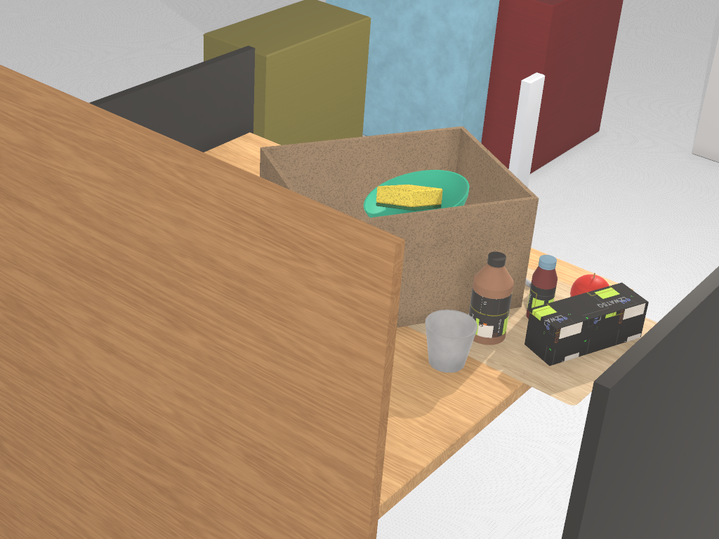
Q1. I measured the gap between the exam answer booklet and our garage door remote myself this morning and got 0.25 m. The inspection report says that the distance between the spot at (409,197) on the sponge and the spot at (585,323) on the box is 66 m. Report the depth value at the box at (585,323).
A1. 1.97 m

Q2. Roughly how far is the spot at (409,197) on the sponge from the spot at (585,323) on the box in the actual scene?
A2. Roughly 0.37 m. The 66 m figure must have the wrong number or unit.

